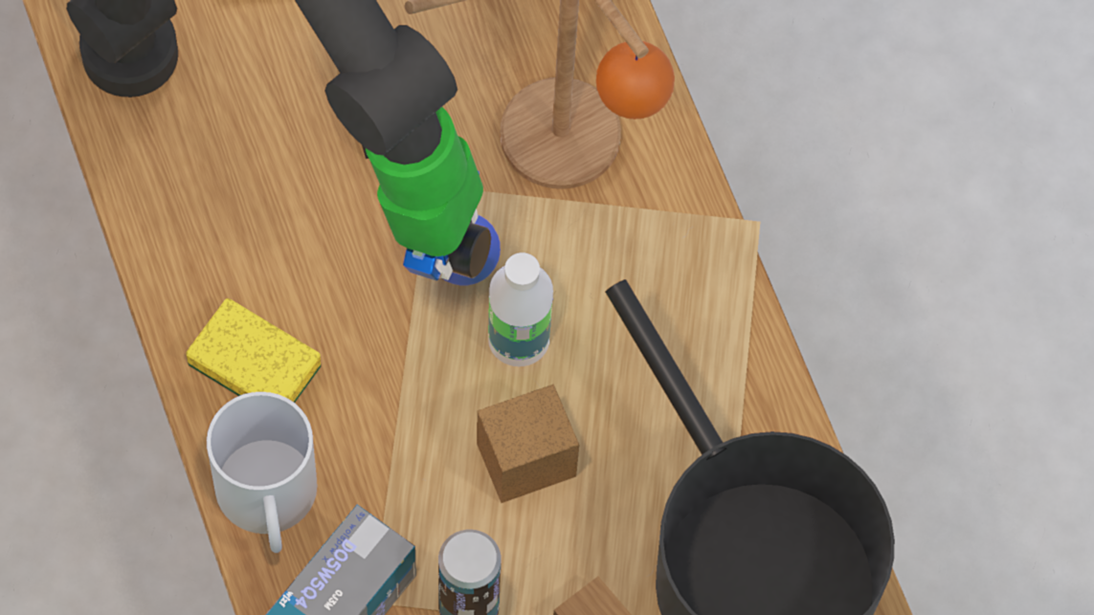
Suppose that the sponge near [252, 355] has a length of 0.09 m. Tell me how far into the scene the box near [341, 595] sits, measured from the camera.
2.38 m.
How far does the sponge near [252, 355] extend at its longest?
0.09 m.
